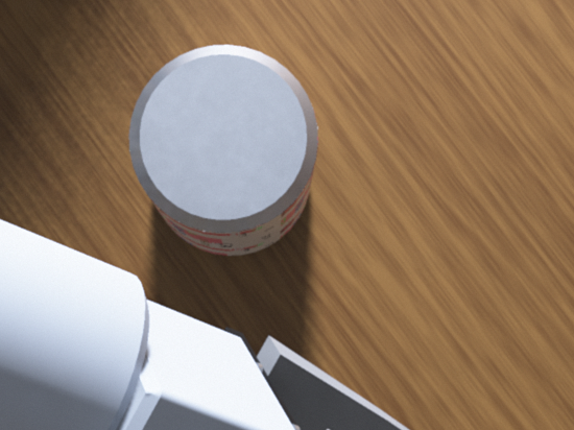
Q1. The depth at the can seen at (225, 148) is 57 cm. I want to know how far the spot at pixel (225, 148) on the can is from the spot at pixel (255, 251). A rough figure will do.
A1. 11 cm

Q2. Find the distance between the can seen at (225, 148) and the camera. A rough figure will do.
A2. 57 cm

